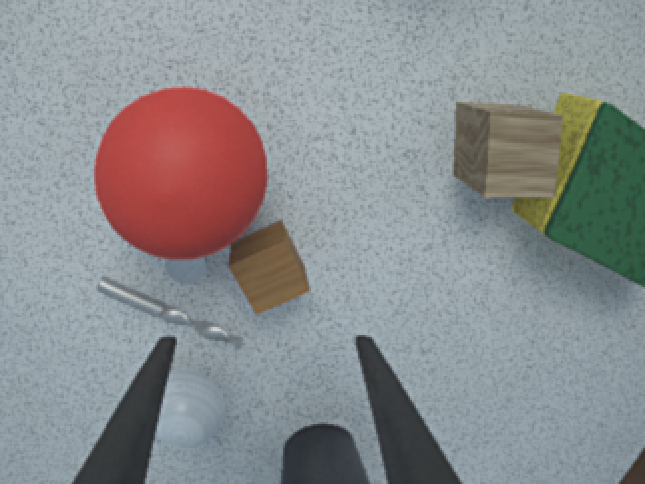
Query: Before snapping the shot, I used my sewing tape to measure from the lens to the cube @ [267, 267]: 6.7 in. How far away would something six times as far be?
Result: 40.2 in.
